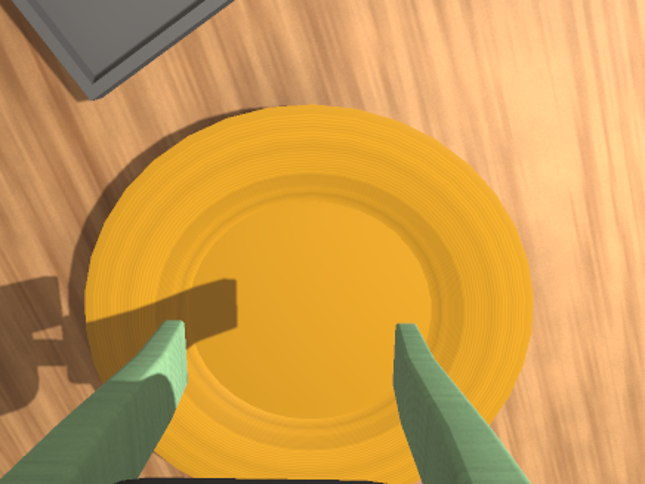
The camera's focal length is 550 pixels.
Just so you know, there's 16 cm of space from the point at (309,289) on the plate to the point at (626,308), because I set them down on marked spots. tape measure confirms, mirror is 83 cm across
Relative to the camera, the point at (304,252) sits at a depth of 25.9 cm.
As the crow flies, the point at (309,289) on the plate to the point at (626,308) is 16 cm.
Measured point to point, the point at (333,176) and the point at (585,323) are 15.2 cm apart.
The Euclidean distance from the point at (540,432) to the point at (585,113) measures 17.2 cm.
